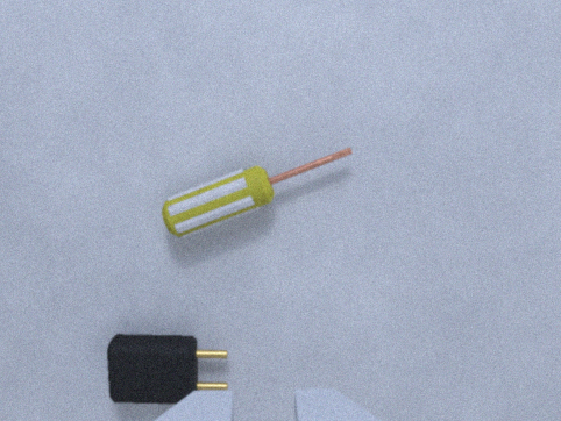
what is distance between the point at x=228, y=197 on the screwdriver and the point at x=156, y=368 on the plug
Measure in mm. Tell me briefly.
Approximately 100 mm.
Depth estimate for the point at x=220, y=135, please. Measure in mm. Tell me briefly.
Maybe 318 mm.
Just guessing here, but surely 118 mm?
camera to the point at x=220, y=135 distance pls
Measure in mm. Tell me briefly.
Roughly 318 mm.
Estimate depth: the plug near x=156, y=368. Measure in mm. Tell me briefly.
Around 333 mm.
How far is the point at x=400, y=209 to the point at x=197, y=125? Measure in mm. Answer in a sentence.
They're about 112 mm apart.
